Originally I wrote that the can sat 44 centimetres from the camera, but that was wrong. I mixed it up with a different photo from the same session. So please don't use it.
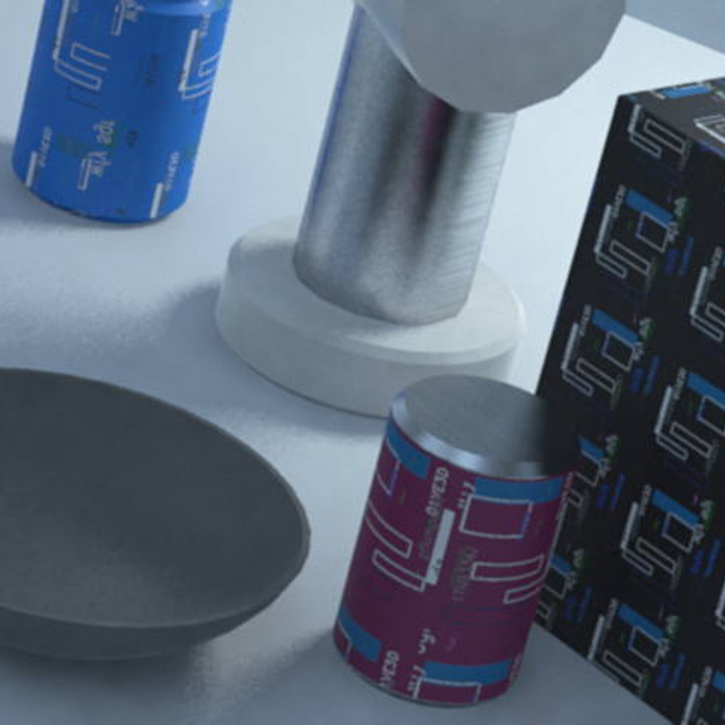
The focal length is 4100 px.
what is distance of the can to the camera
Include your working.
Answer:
Real size ≈ 7.2 cm
Opposite edges: (363, 517), (547, 566)
Size in pixels = √((547 − 363)² + (566 − 517)²) = 190 px
Distance = focal length × real size / size in pixels = 4100 × 7.2 / 190 = 155.4 cm
